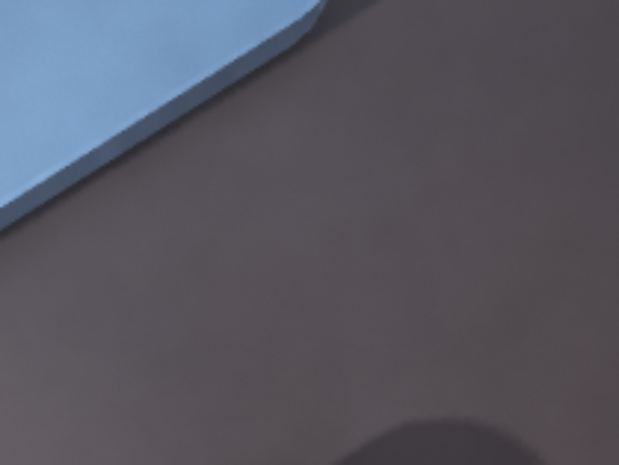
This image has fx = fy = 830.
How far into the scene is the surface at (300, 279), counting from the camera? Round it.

28 centimeters

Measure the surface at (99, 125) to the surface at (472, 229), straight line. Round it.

13 centimeters

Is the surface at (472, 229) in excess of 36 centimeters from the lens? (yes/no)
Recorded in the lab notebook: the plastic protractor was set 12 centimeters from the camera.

No

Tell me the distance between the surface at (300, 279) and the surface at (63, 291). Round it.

8 centimeters

